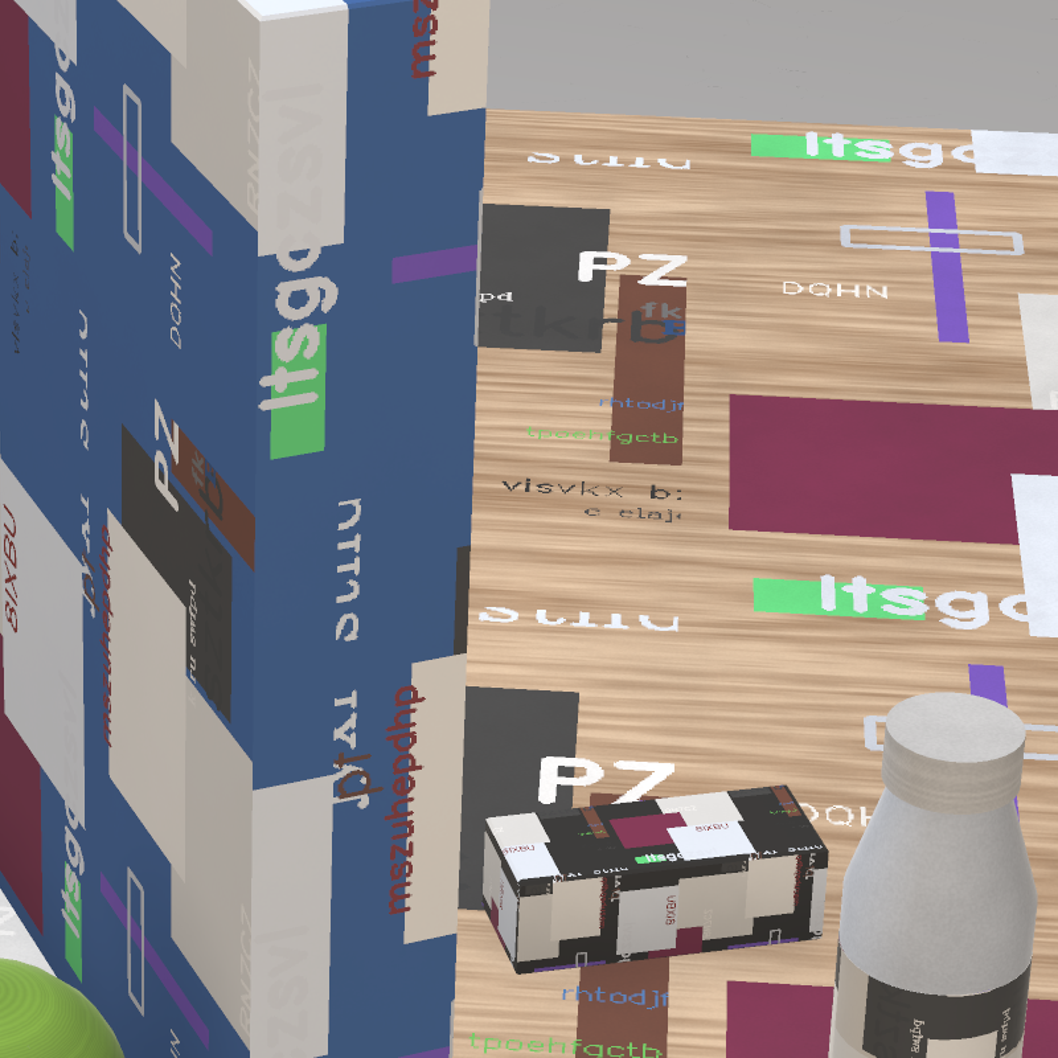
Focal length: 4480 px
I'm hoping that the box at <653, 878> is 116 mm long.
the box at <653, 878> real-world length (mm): 87
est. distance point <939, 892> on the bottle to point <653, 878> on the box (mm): 162
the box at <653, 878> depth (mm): 1123
